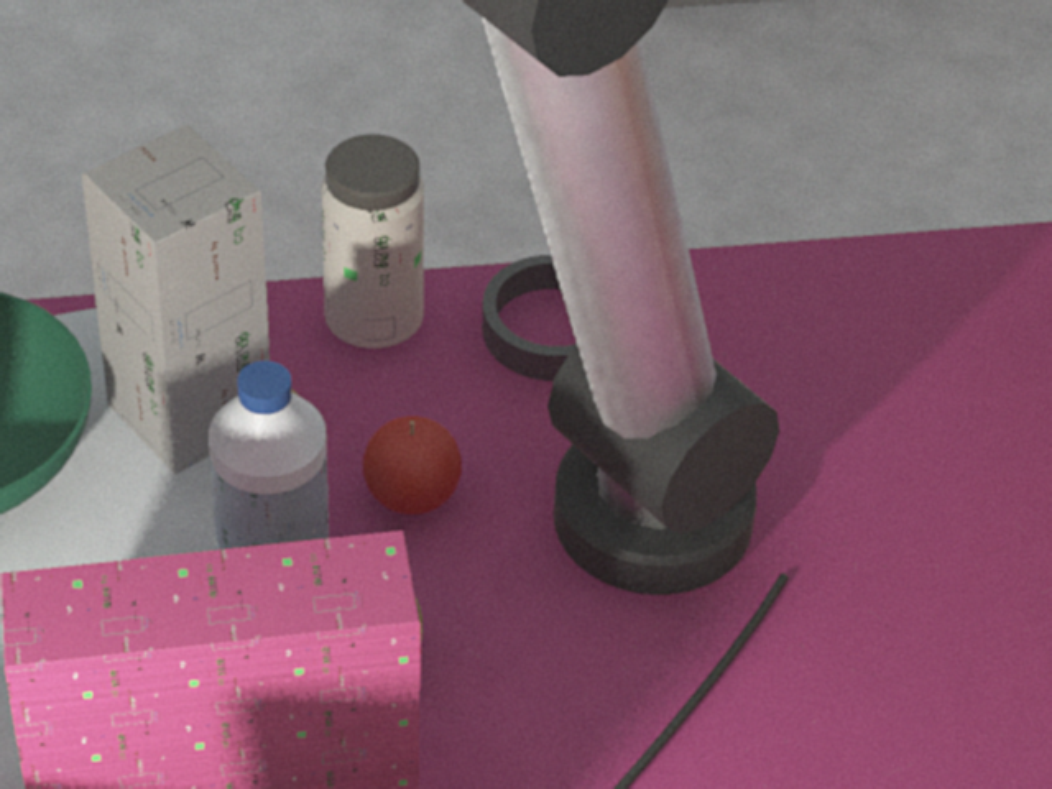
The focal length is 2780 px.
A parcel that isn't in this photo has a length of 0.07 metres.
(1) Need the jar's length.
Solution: 0.14 metres.
